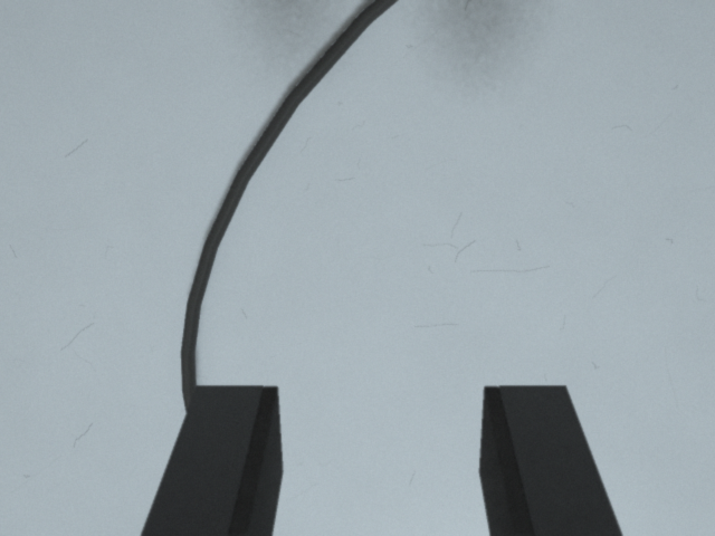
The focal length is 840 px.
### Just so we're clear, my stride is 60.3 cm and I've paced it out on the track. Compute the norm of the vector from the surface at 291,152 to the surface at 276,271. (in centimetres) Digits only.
3.3

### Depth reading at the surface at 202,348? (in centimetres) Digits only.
23.4

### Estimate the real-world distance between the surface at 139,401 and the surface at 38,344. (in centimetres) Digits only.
3.4

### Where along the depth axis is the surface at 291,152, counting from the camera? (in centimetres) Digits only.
22.7

